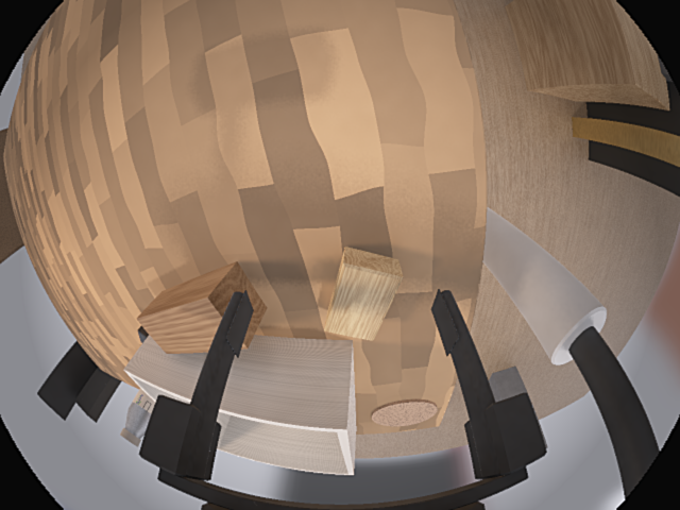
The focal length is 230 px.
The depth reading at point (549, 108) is 65.3 cm.
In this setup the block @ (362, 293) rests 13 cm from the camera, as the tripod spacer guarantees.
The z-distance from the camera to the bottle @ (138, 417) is 17.2 cm.
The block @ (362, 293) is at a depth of 13 cm.
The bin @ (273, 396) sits 13.6 cm from the camera.
